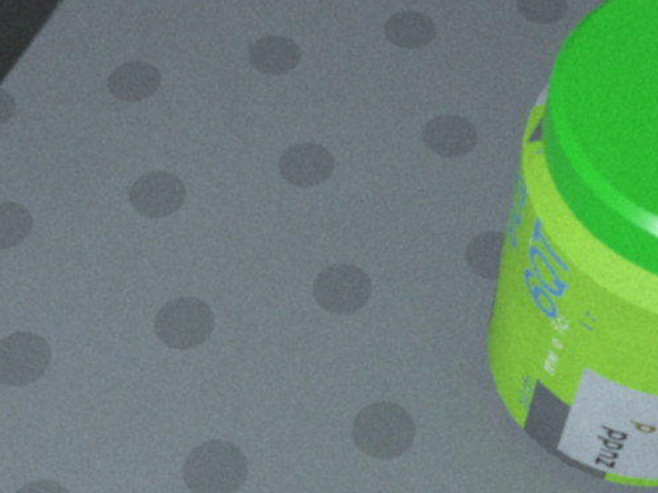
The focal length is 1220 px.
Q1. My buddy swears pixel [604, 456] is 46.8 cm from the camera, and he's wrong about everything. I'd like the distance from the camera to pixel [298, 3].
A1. approx. 37.3 cm

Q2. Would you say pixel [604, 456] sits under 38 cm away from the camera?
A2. yes

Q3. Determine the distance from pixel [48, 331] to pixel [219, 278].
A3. approx. 4.5 cm

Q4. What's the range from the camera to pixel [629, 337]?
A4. approx. 22.8 cm

